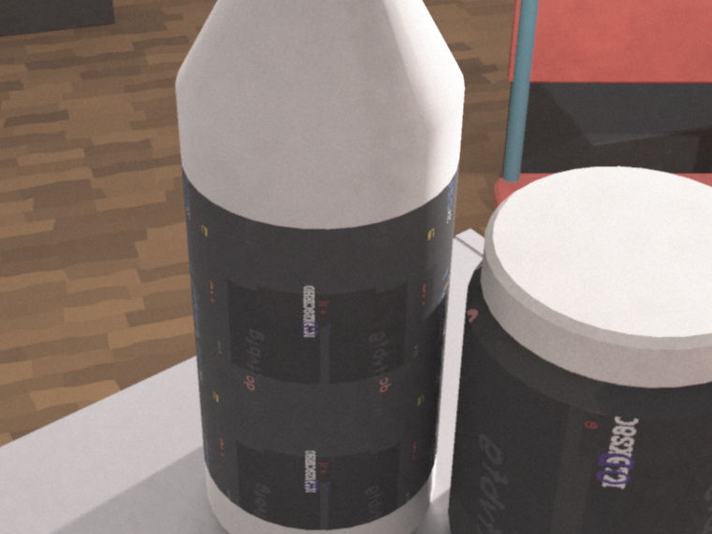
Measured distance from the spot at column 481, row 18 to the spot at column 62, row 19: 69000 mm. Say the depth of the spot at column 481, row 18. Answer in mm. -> About 3670 mm
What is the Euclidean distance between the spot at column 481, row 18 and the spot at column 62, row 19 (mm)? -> Roughly 1181 mm. The 69000 mm figure must have the wrong number or unit.
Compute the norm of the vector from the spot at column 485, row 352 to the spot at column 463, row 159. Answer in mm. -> About 2778 mm
